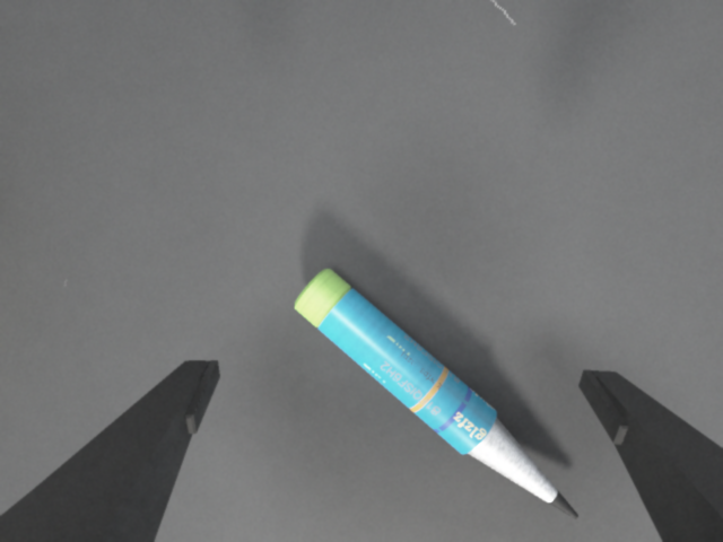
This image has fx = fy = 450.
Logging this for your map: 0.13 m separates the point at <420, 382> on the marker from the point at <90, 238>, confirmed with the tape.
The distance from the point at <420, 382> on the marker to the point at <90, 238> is 0.13 m.
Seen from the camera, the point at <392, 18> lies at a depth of 0.145 m.
